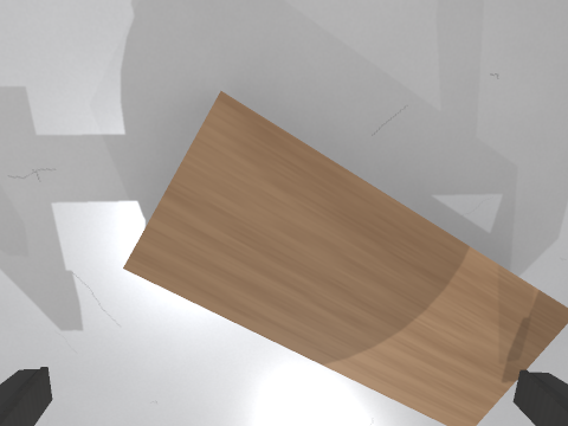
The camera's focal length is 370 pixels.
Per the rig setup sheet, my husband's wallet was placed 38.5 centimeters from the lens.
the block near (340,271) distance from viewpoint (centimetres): 8.2
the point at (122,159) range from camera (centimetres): 8.8
